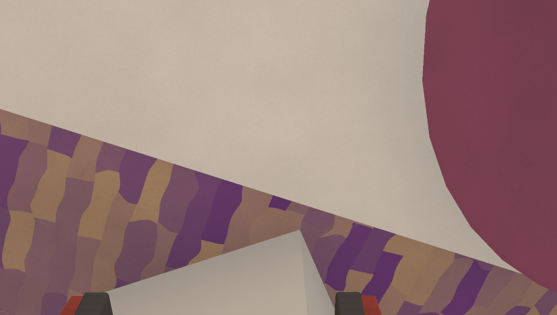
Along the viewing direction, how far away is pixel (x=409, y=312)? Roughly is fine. 24cm
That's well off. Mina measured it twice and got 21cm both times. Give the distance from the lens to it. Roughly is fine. 21cm
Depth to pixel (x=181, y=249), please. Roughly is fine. 19cm
